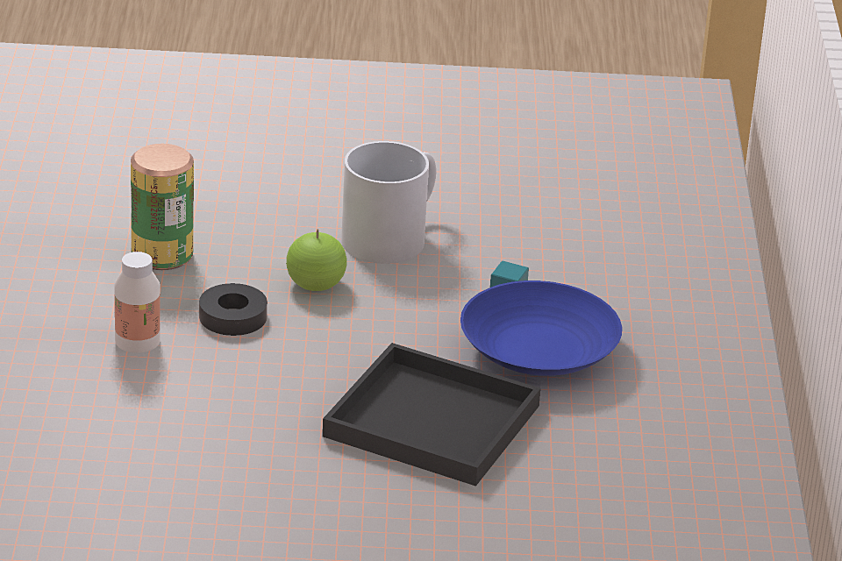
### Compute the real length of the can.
About 13 centimeters.

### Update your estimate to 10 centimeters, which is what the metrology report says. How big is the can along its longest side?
10 centimeters.

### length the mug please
About 10 centimeters.

